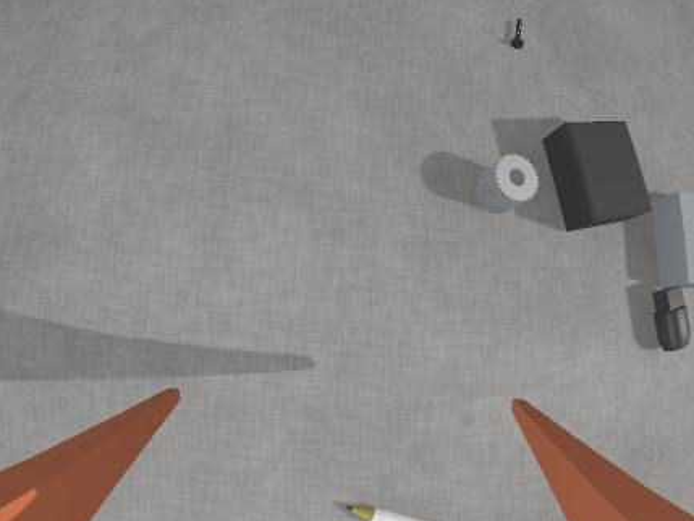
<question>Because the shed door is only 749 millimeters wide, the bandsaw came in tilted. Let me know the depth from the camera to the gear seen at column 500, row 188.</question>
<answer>Roughly 171 millimeters from the viewpoint.</answer>
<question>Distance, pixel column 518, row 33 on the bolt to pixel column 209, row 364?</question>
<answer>Around 224 millimeters, point to point.</answer>
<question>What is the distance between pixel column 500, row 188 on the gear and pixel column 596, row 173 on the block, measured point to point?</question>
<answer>Approximately 51 millimeters.</answer>
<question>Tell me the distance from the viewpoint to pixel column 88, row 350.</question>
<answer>160 millimeters or so.</answer>
